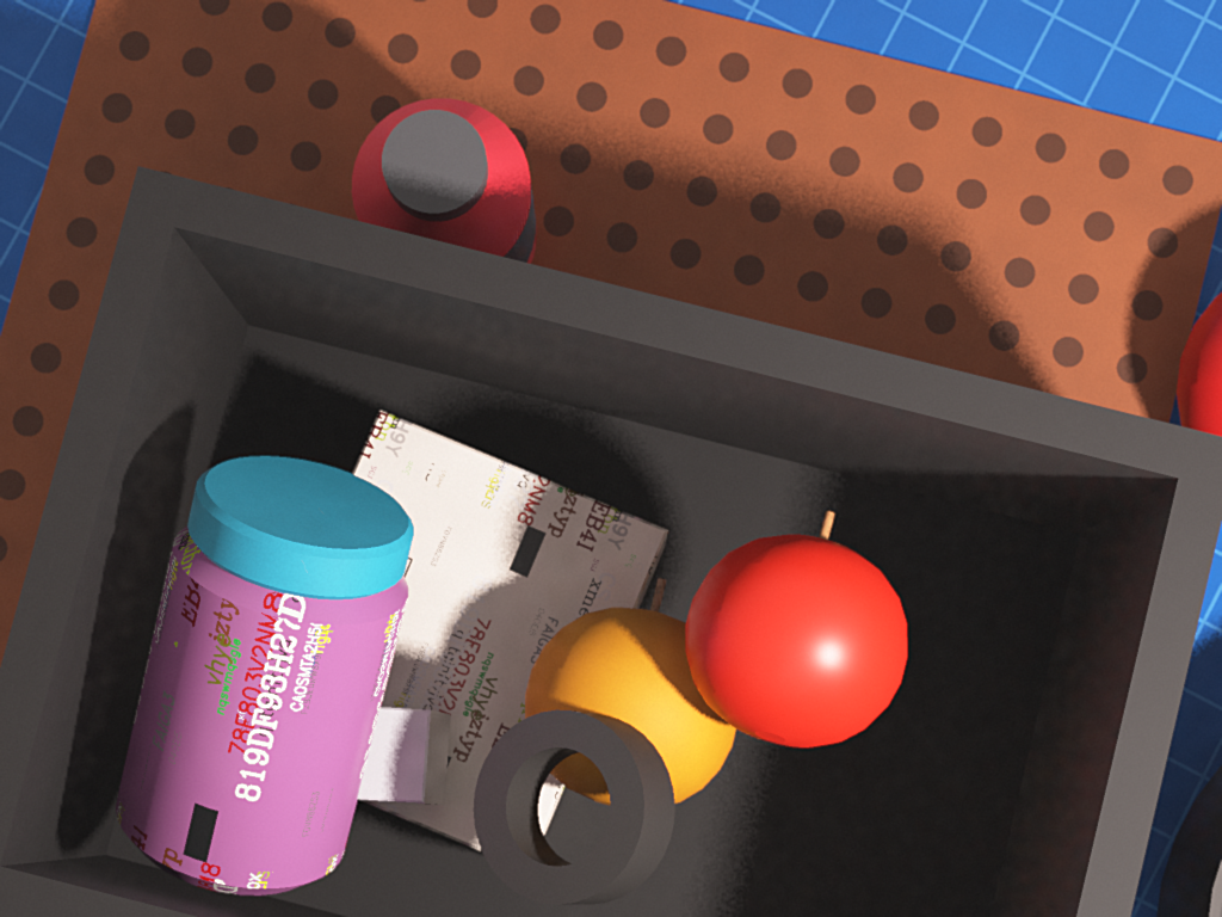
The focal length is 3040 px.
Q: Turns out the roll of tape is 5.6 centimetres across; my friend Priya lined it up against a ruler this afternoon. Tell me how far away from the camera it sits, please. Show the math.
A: Physical span = 5.6 cm (given)
Endpoints: (474, 807), (674, 807)
Span in the image = 674 - 474 = 200 px
Distance = focal length * physical span / span in the image = 3040 * 5.6 / 200 = 85.1 cm
